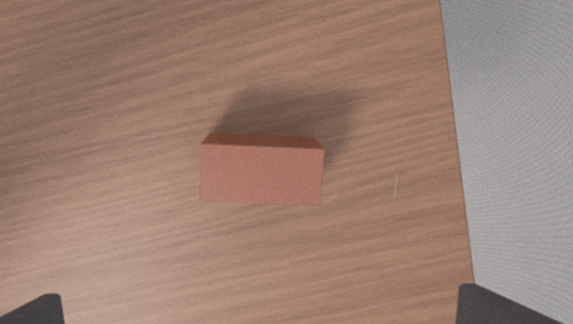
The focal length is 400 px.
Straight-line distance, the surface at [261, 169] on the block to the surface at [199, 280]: 129 millimetres.
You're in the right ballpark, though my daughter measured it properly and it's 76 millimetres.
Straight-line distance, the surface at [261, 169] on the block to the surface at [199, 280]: 76 millimetres.
